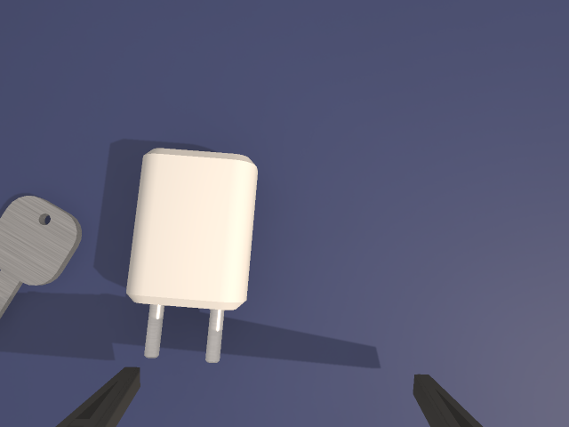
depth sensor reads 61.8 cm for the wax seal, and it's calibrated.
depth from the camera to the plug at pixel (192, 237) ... 12.3 cm
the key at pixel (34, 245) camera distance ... 14 cm
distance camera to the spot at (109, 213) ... 14.5 cm
